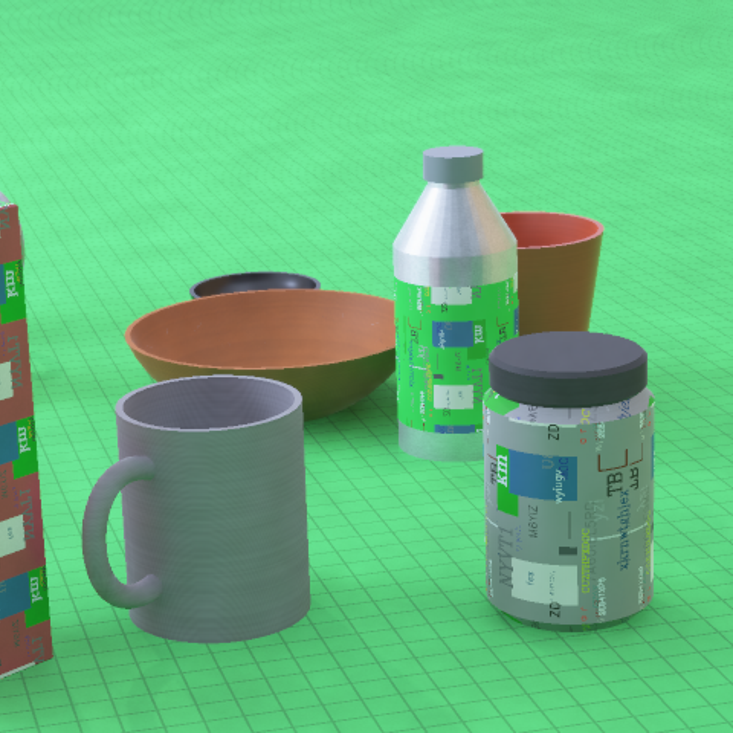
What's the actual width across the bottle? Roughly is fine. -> 0.06 m
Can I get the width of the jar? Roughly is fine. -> 0.07 m
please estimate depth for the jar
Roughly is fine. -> 0.87 m
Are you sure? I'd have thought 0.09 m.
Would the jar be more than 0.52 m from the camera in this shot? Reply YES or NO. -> YES
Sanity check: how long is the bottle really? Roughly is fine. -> 0.16 m
